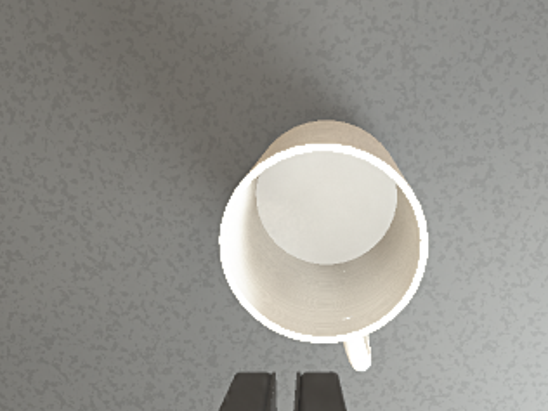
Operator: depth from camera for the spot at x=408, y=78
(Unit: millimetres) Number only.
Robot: 348
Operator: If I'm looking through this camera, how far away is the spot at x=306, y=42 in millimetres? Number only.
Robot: 350
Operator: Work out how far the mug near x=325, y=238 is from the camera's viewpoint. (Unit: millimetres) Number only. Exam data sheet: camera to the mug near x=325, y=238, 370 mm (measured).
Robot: 370
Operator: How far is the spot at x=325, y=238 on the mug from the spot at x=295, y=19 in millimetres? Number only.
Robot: 129
